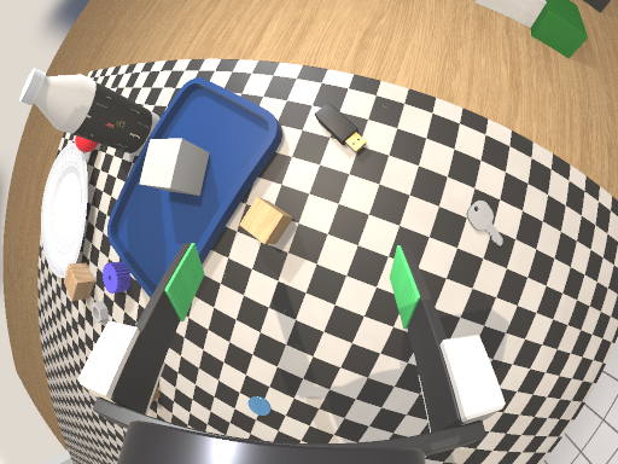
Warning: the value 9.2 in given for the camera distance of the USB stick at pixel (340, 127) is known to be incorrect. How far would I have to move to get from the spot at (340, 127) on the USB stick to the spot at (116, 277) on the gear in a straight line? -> 10.9 in.
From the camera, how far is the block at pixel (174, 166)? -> 7.3 in.
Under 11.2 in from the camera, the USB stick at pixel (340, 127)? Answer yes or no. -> Yes.
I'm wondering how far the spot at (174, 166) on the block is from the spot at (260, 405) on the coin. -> 9 in.
